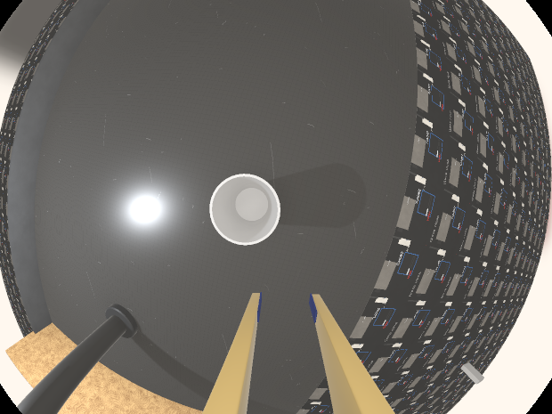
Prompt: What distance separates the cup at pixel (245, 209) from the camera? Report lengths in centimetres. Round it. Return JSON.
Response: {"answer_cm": 31}

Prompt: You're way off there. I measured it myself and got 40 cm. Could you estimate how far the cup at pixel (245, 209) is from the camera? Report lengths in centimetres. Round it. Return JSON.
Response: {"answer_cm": 40}

